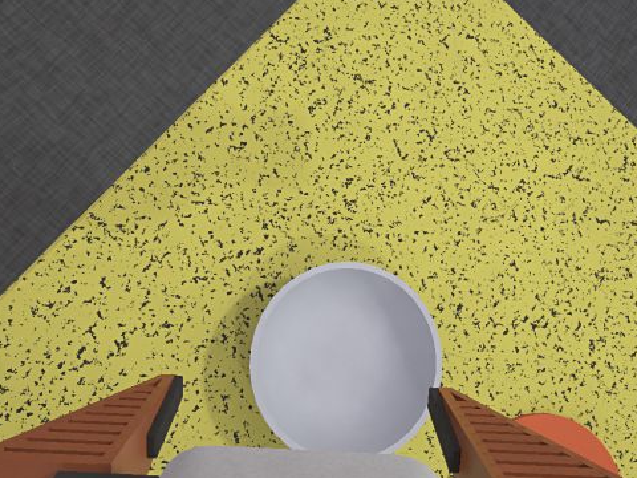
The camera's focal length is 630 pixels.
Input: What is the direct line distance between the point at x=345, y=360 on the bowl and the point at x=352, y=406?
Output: 2.2 cm.
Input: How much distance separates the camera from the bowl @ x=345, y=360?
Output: 31.2 cm.
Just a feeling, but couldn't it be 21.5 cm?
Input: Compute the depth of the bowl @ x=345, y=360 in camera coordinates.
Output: 31.2 cm.
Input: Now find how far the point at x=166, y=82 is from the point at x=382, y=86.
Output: 75.5 cm.
